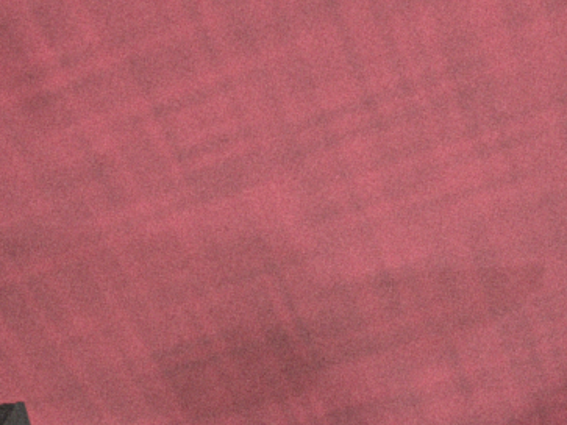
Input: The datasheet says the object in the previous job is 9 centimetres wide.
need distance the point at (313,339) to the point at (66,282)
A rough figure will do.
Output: 6 centimetres
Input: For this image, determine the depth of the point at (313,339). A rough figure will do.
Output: 17 centimetres
